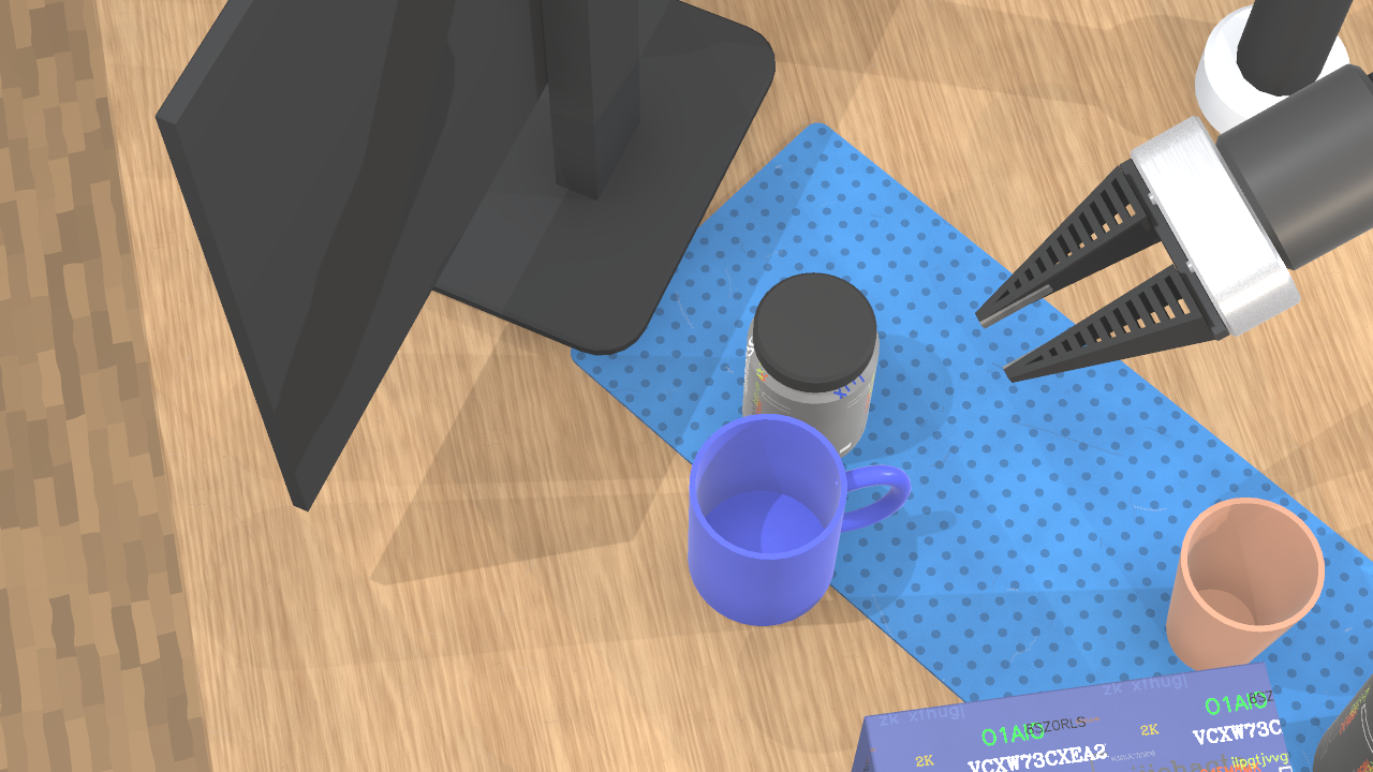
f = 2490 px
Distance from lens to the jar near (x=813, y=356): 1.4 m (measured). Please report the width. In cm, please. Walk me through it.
Distance from the camera ≈ 140.0 cm (your figure)
Endpoints: (747, 350), (874, 373)
Size in pixels = √((874 − 747)² + (373 − 350)²) = 129 px
Actual size = distance from the camera × size in pixels ÷ focal length = 140.0 × 129 ÷ 2490 = 7.3 cm
